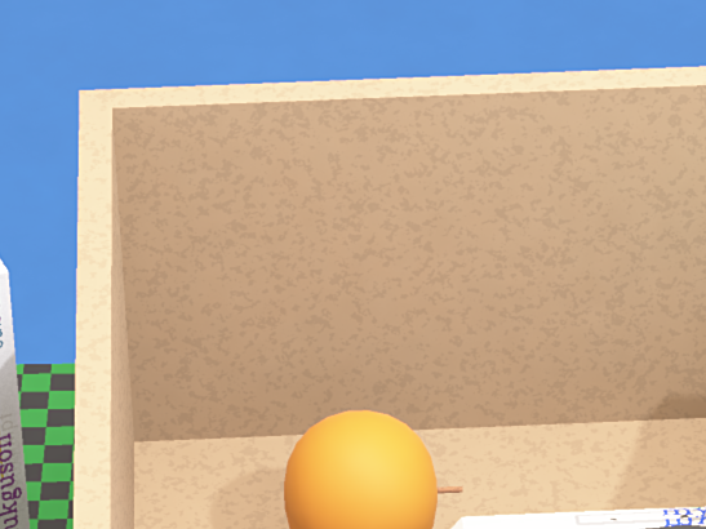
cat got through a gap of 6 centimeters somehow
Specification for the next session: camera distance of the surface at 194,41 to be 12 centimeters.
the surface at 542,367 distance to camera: 193 centimeters
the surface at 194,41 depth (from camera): 327 centimeters
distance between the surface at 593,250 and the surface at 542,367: 6 centimeters
